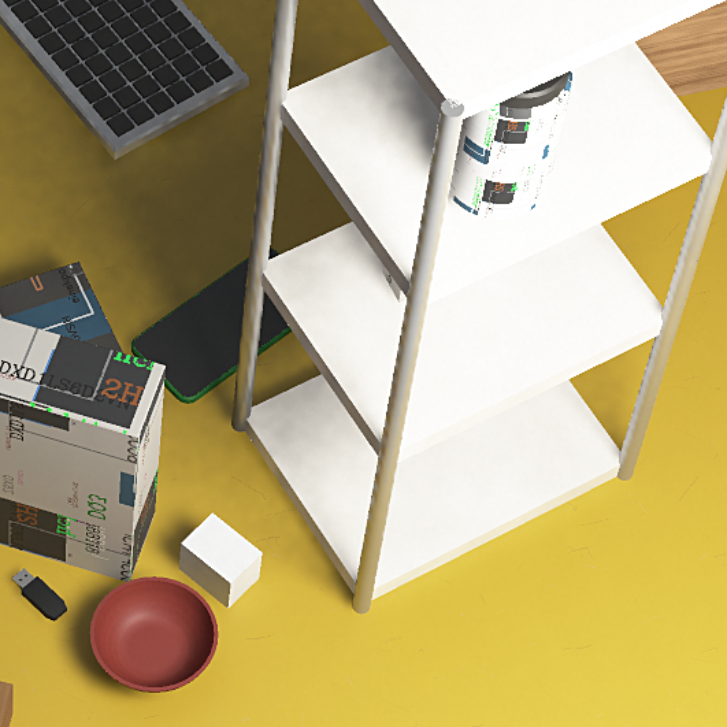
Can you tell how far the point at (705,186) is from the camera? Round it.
Around 2.2m

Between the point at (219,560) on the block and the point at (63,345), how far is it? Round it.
Around 0.2m

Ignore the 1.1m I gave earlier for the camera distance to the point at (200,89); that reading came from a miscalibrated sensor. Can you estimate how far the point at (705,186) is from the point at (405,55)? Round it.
Around 0.3m

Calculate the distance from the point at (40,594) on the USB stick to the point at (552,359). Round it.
Around 0.4m

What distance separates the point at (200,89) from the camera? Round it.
Around 2.7m

